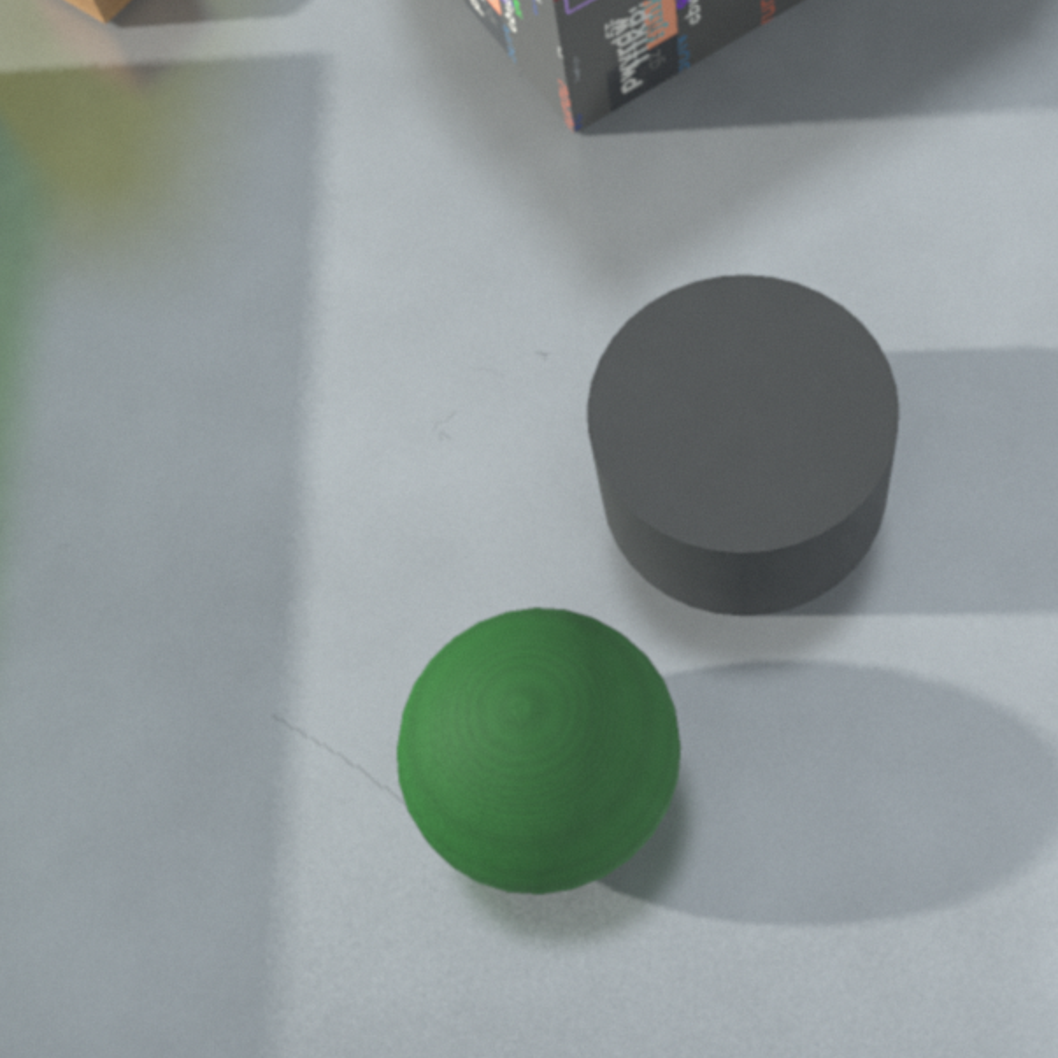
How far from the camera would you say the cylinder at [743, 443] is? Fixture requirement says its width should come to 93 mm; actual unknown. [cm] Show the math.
True size ≈ 4.6 cm
Endpoints: (596, 474), (899, 414)
Apparent size = √((899 - 596)² + (474 - 414)²) = 309 px
Focal length ≈ 1700 px
Depth = focal length · true size / apparent size = 1700 · 4.6 / 309 = 25.3 cm
